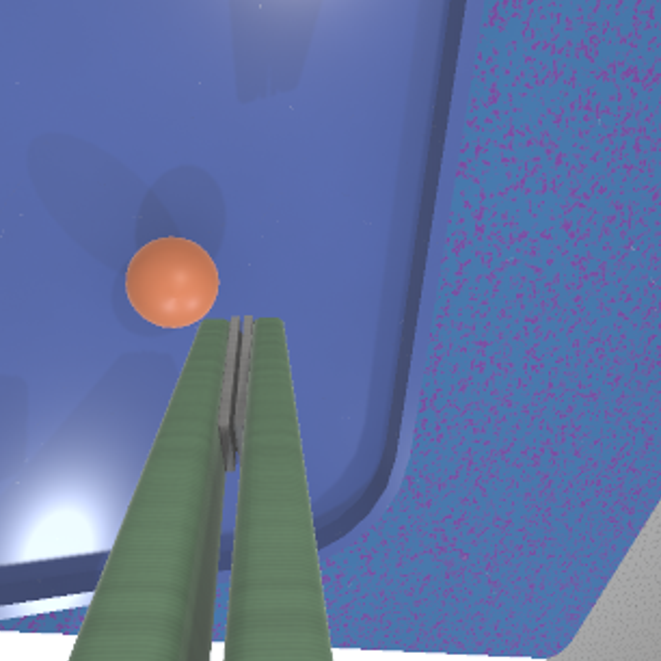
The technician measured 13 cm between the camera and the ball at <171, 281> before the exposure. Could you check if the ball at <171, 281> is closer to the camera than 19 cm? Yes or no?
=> Yes.
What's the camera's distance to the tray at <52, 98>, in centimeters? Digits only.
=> 12.6
